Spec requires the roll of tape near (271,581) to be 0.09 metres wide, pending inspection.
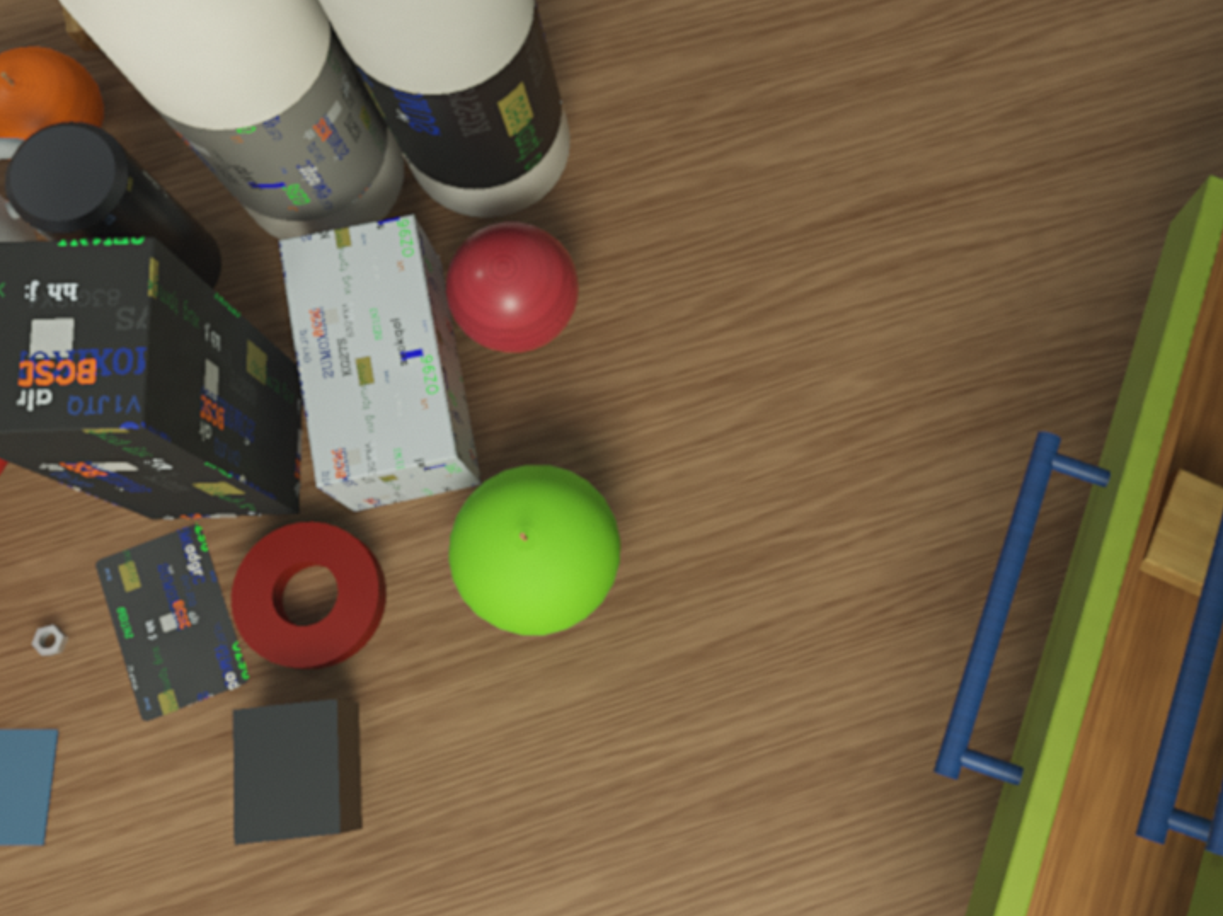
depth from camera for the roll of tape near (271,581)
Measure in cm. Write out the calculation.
True size ≈ 7.4 cm
Opposite edges: (232, 595), (385, 595)
Size in pixels = 385 - 232 = 153 px
Focal length ≈ 1480 px
Depth = focal length * true size / size in pixels = 1480 * 7.4 / 153 = 71.6 cm
